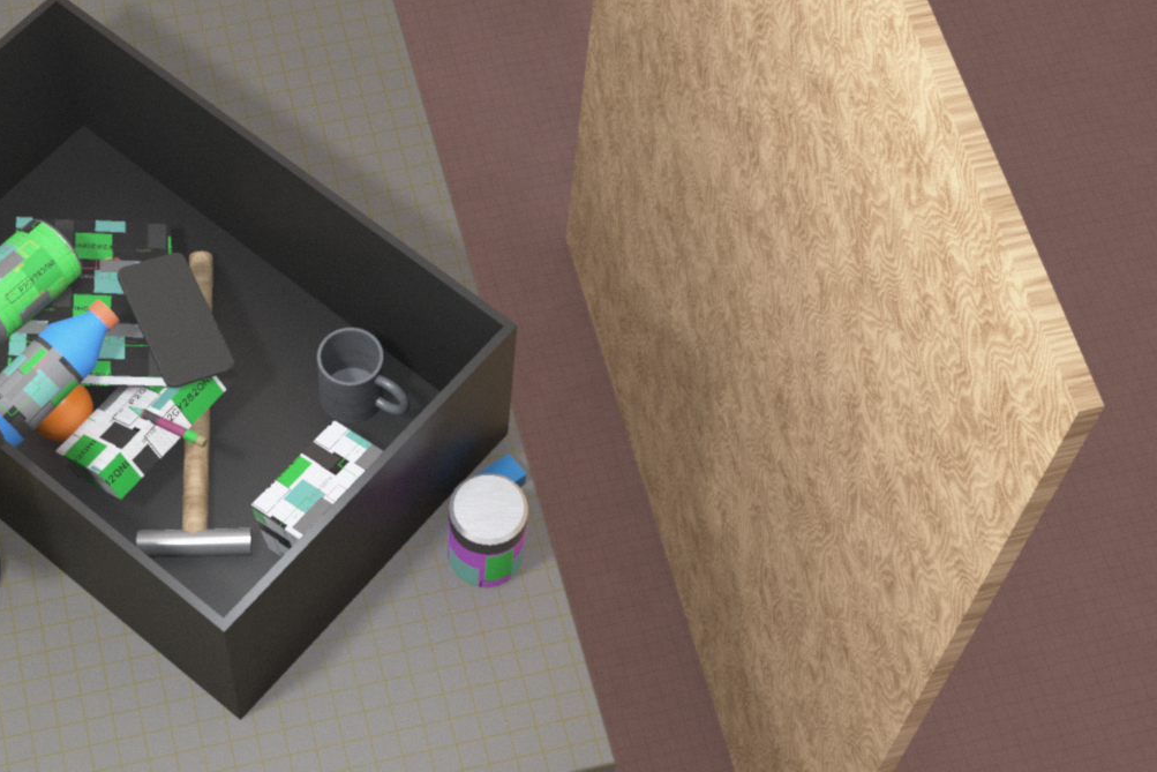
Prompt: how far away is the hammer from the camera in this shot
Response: ~2.21m

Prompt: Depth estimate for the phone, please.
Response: ~2.2m

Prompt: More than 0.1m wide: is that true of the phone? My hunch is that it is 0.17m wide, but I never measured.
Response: no

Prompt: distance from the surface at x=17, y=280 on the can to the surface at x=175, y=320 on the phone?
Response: ~0.16m

